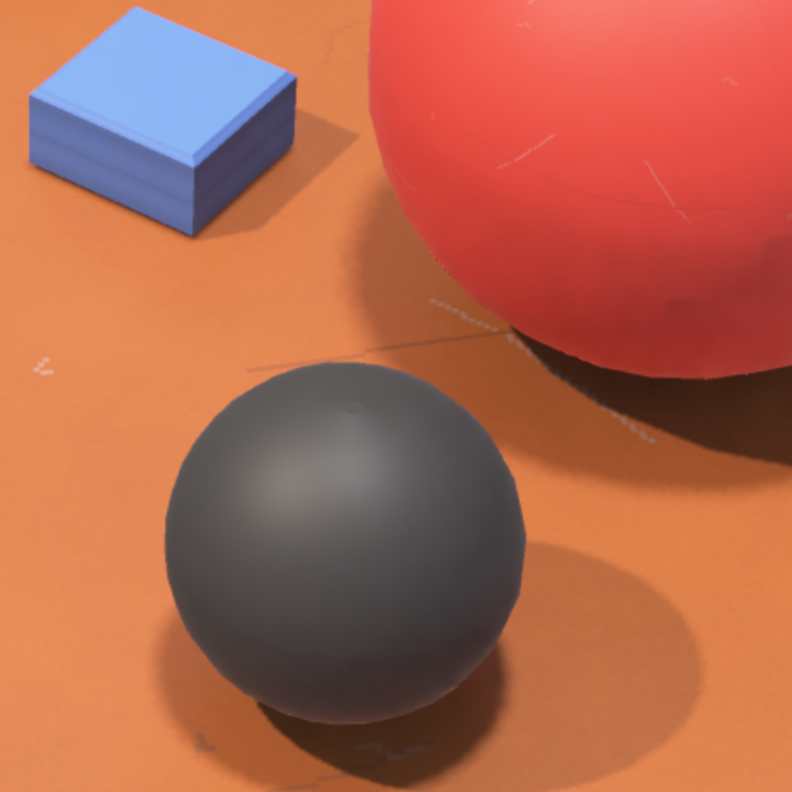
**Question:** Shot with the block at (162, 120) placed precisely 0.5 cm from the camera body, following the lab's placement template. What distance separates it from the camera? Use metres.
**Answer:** About 0.501 m, going by the photo. Is 0.5 cm a typo?

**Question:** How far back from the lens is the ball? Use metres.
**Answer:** 0.411 m

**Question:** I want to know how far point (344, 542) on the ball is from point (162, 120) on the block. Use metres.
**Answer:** 0.102 m

